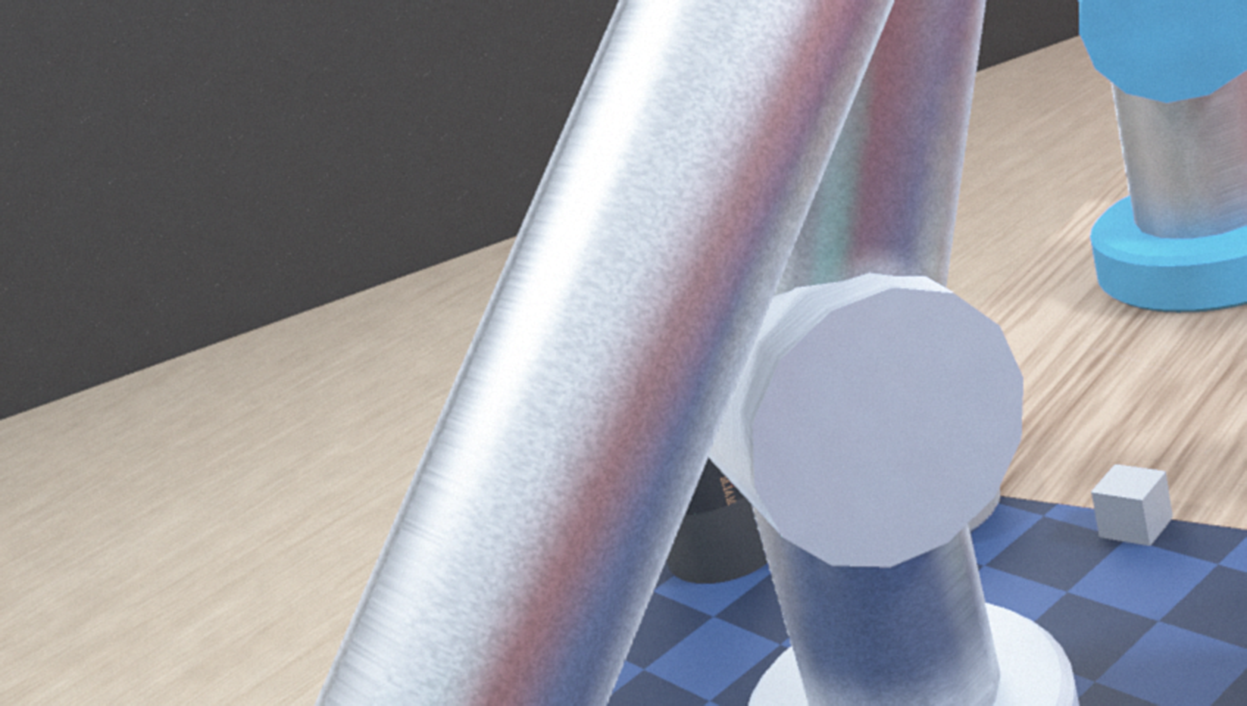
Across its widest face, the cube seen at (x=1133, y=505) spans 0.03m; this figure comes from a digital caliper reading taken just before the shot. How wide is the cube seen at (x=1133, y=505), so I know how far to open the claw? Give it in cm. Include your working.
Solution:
True size = 3.0 cm (from the question)
No estimate is needed, so the answer is 3.0 cm.
